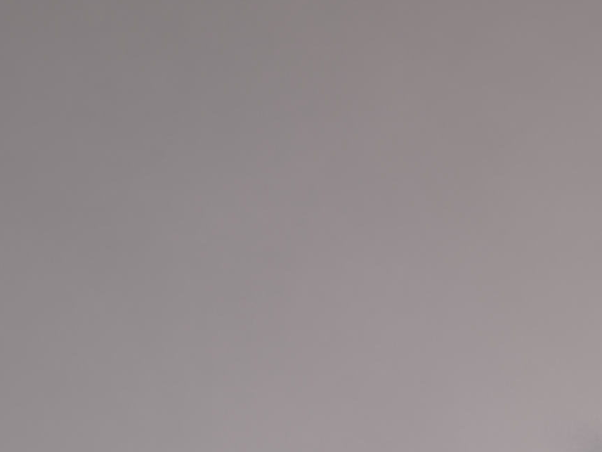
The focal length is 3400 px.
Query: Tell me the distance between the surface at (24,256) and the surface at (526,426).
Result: About 0.151 metres
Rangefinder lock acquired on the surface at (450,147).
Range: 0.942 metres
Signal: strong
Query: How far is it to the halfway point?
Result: 0.471 metres
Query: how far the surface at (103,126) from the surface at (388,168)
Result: About 0.08 metres
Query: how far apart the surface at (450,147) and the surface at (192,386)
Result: About 0.097 metres
